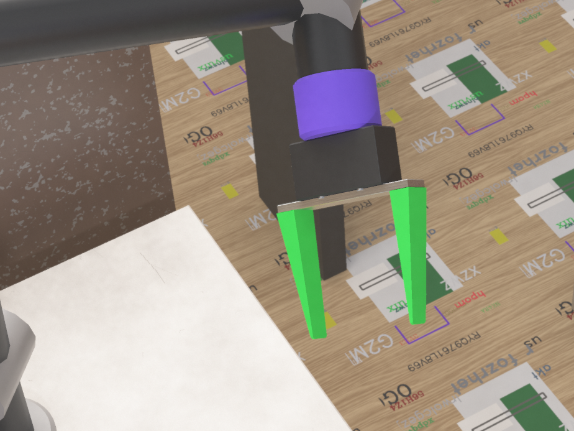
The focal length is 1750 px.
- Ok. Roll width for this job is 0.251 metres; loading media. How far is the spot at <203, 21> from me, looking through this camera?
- roughly 1.22 metres
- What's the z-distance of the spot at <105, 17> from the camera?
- roughly 1.184 metres
